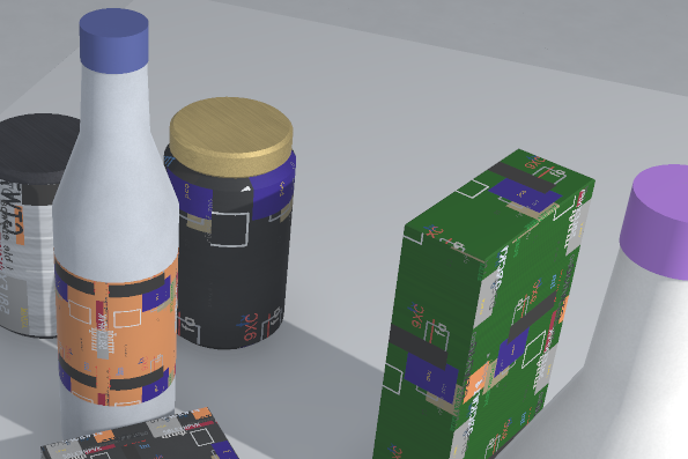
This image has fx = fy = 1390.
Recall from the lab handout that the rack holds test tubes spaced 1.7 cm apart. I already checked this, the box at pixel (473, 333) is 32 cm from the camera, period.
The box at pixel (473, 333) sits 32 cm from the camera.
